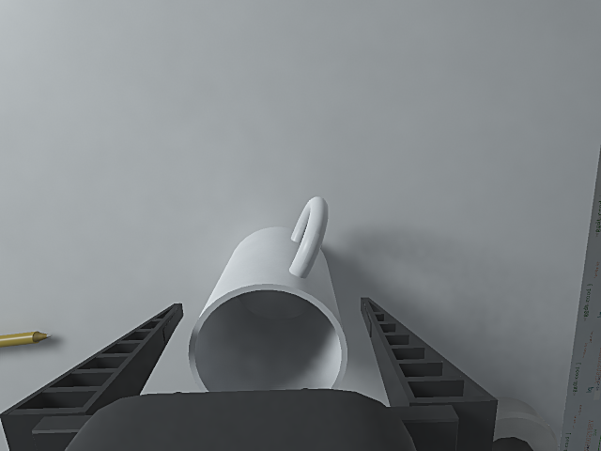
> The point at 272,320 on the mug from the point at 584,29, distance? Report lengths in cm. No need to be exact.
29
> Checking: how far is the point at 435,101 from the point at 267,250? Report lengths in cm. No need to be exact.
15
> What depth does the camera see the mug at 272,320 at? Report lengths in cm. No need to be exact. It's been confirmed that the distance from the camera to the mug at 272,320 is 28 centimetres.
28
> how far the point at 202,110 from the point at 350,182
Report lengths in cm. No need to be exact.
12
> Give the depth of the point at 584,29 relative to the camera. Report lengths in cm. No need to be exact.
24
